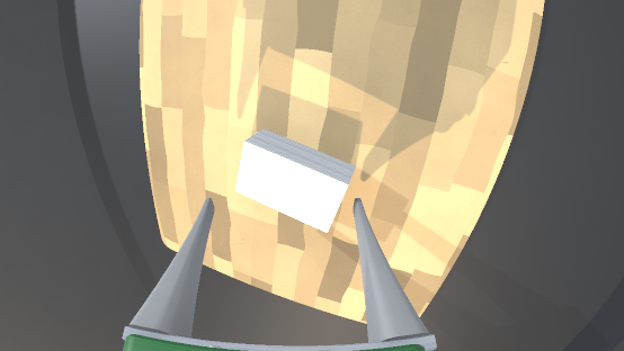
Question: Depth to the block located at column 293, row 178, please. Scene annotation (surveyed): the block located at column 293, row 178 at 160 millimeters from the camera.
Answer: 160 millimeters.

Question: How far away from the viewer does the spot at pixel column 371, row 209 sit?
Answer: 182 millimeters.

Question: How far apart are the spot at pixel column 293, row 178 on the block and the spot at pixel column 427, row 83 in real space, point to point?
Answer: 91 millimeters.

